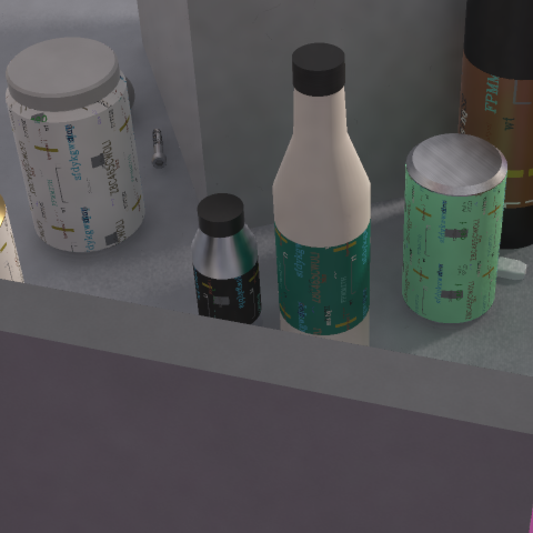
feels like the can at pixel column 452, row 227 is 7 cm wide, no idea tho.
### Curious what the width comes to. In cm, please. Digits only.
6.3

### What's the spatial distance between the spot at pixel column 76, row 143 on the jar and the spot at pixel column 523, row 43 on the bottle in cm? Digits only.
31.3

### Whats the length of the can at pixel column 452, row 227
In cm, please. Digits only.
13.2

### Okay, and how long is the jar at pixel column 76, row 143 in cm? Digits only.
15.7

